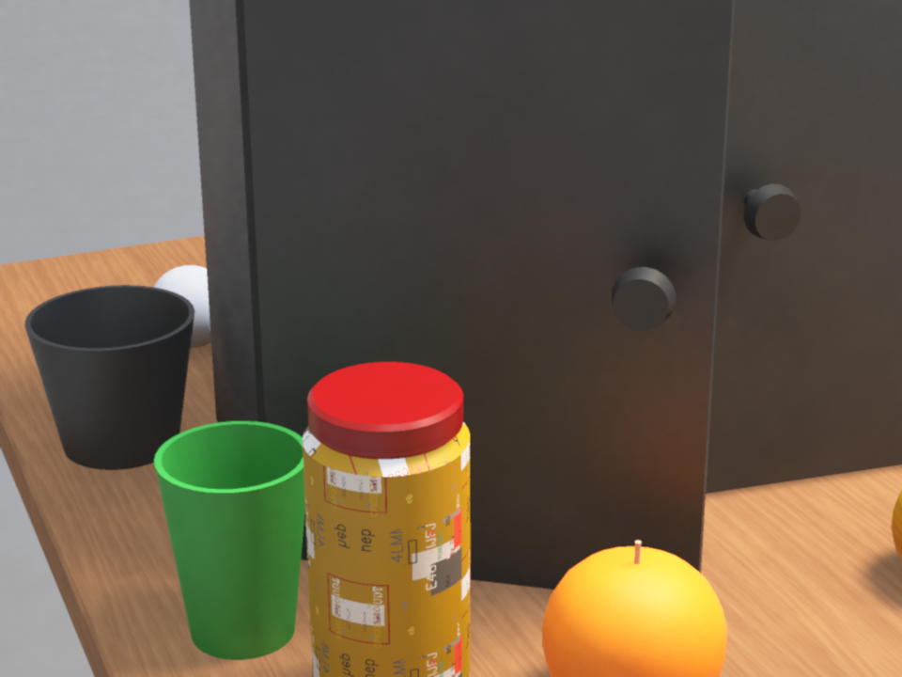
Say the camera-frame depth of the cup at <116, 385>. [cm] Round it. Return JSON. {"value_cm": 94}
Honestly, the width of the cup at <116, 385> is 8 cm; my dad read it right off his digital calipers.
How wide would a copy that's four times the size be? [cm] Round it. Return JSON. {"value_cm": 32}
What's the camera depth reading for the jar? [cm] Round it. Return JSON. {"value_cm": 72}
